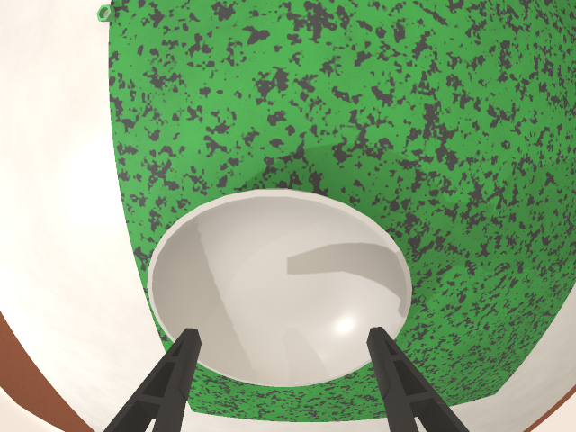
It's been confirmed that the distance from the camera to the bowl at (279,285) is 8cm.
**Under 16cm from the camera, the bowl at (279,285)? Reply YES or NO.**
YES

